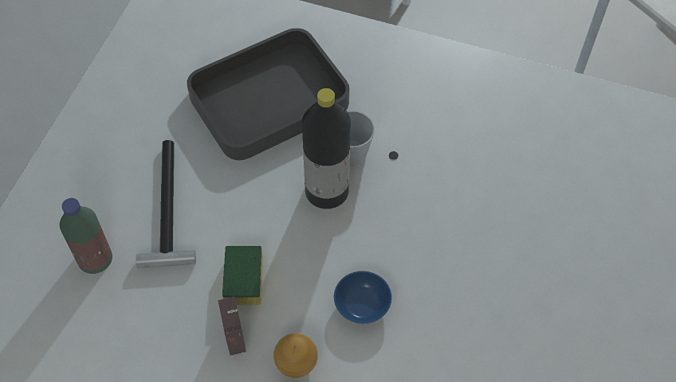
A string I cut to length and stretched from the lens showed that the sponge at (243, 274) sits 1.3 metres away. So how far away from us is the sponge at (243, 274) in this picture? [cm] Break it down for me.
Depth: about 130.0 cm (as stated)
No estimate is needed, so the answer is 130.0 cm.
